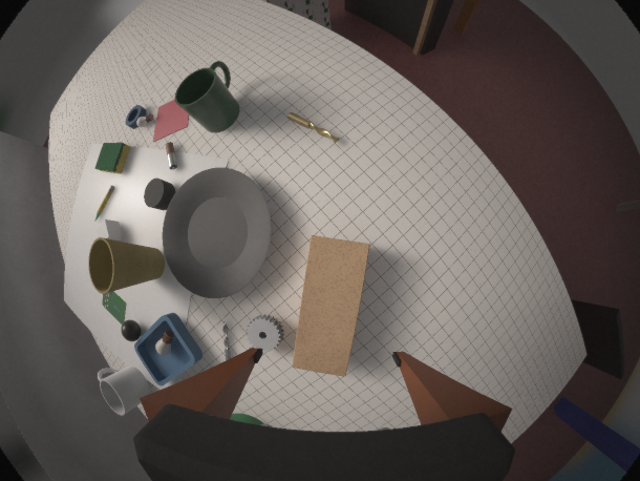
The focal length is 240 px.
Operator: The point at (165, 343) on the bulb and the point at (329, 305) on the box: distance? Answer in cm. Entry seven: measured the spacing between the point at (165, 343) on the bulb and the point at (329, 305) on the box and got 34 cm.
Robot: 34 centimeters
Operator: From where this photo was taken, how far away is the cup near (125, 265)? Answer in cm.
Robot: 28.9 centimeters
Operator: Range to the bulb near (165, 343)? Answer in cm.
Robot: 36.5 centimeters
